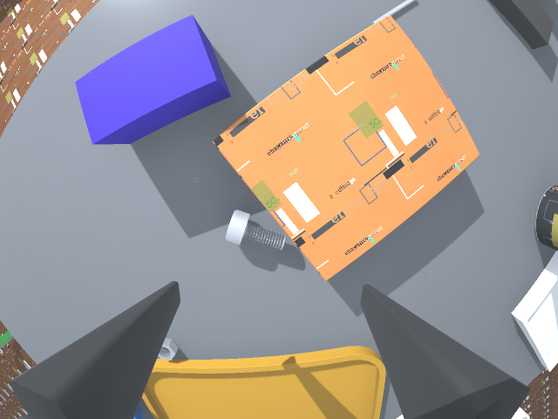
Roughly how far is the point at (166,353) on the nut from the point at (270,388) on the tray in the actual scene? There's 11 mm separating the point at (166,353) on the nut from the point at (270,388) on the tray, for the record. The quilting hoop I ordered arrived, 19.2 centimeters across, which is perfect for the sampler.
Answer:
11 mm can't be right. It looks like about 10.7 centimeters.
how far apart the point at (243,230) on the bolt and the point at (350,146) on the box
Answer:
Around 8.7 centimeters.
